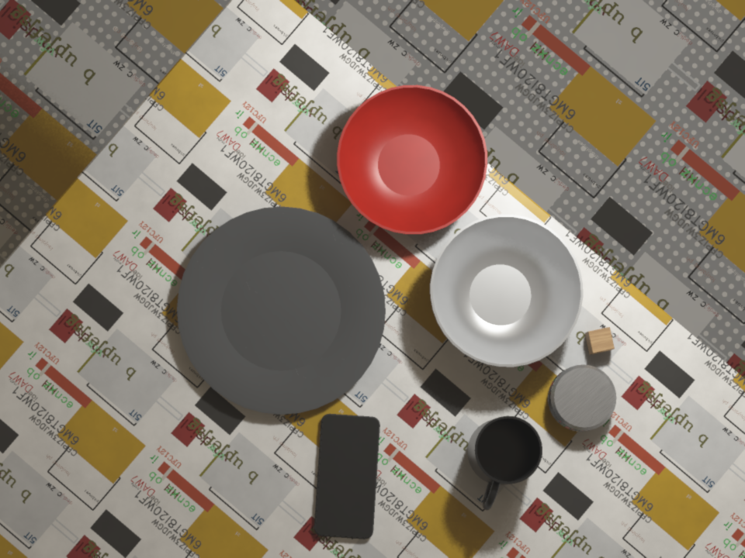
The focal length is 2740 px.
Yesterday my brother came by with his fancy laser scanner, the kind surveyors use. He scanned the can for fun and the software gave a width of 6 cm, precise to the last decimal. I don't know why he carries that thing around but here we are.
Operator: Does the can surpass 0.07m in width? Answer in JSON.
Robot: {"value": false}
